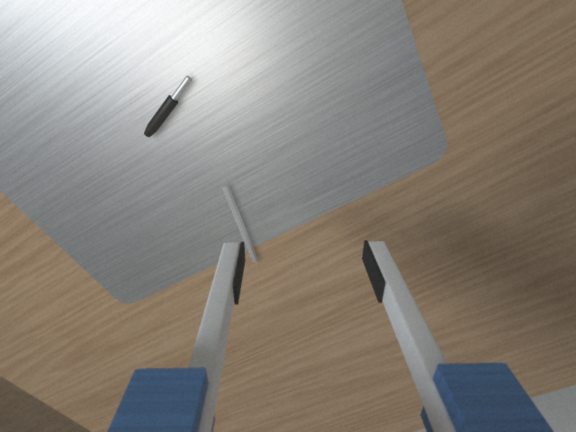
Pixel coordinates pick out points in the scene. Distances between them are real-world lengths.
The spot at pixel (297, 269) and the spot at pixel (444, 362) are 19.2 cm apart.
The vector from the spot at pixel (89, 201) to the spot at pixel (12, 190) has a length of 5.8 cm.
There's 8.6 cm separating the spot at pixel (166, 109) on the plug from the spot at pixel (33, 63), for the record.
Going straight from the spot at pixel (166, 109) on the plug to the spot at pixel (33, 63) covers 8.6 cm.
